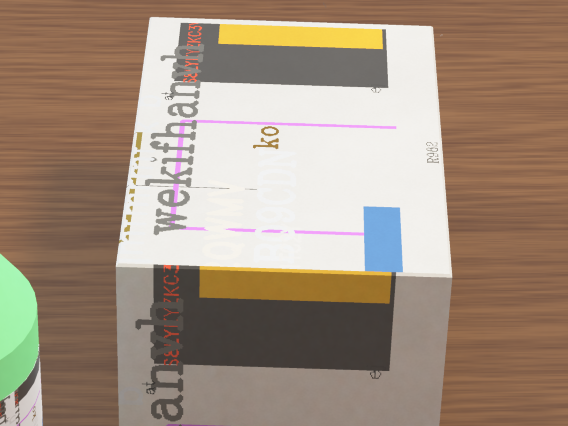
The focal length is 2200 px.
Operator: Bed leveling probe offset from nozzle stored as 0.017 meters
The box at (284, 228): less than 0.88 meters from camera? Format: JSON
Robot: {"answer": true}
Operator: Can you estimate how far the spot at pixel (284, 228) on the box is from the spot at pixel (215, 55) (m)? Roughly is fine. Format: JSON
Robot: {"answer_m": 0.11}
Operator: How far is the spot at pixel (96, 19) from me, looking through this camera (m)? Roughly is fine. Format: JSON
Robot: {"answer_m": 0.93}
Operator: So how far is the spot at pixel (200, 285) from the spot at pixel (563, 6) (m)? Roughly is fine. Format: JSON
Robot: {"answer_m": 0.34}
